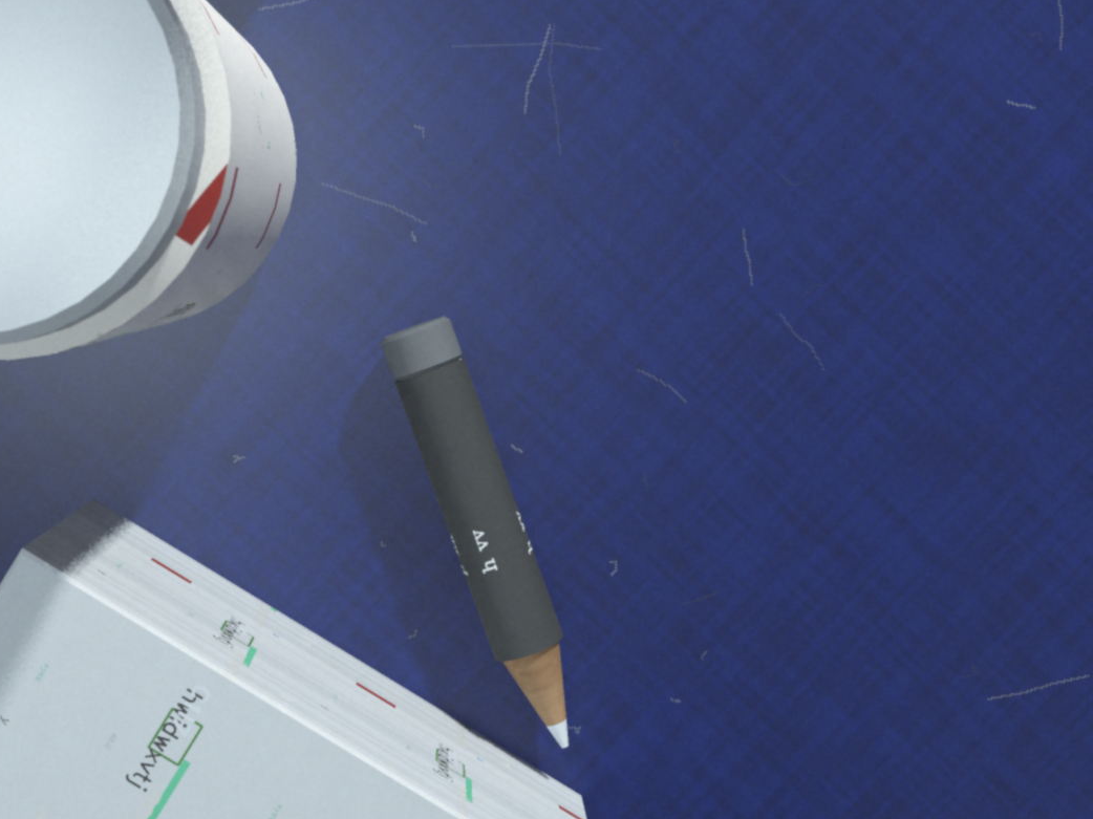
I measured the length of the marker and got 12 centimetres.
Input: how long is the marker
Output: 12 centimetres
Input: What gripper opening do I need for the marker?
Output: ~1.9 centimetres
